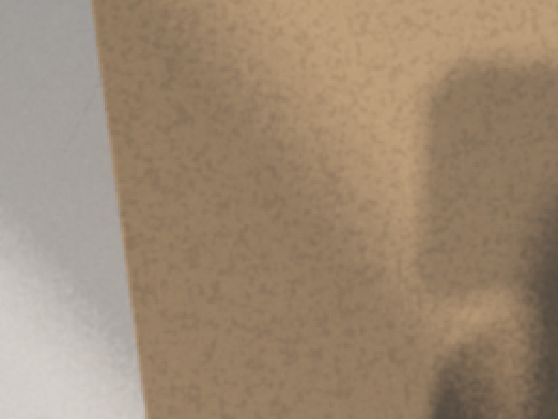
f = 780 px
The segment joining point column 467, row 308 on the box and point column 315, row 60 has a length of 5.5 centimetres.
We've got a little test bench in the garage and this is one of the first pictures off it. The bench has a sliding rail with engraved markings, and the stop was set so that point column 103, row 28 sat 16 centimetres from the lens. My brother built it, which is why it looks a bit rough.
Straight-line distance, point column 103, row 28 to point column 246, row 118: 3.2 centimetres.
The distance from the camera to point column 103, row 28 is 16 centimetres.
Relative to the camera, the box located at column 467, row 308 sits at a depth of 15 centimetres.
